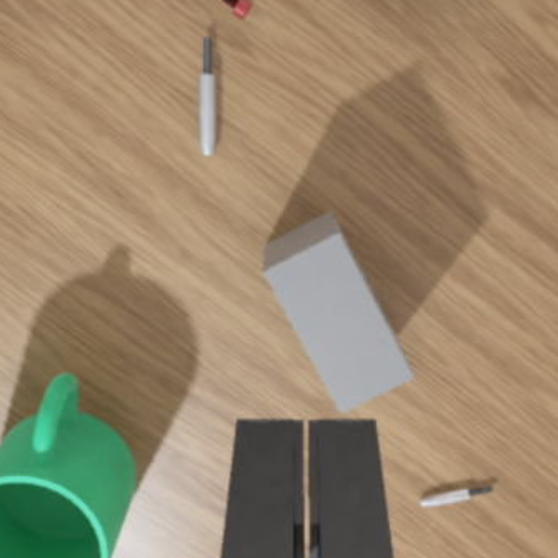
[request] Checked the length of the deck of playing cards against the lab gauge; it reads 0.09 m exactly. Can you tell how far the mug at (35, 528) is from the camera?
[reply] 0.468 m
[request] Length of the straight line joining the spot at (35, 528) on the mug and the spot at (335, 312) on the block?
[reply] 0.227 m
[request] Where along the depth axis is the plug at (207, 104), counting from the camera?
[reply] 0.407 m
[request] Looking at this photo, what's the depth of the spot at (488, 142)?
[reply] 0.421 m
